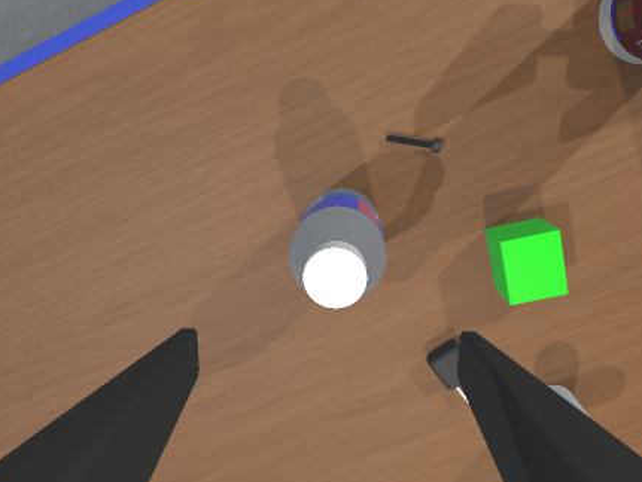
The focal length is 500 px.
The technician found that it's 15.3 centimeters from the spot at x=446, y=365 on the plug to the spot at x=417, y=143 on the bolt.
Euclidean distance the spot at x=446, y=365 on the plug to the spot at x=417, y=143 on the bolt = 15.3 centimeters.
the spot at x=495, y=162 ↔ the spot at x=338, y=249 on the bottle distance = 15.3 centimeters.
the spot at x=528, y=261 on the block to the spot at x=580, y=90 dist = 11.3 centimeters.
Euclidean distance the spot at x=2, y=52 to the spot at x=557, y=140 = 124.4 centimeters.
